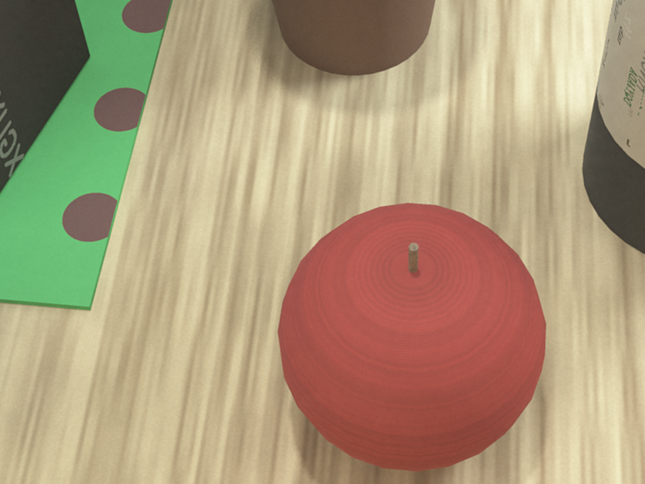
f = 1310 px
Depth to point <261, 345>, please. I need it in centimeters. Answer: 41.3 cm
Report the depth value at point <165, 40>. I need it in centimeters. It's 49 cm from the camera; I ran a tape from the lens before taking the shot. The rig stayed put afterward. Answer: 49 cm
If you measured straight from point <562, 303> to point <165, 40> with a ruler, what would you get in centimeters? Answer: 18 cm
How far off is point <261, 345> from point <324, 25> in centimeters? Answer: 11.5 cm
